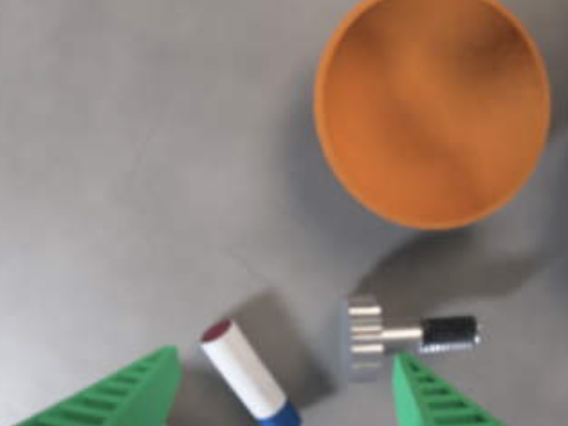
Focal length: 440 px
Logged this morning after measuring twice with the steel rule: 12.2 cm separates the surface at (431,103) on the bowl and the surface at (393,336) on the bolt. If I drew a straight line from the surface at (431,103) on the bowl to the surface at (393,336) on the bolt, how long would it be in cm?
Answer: 12.2
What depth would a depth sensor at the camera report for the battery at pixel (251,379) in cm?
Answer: 23.5
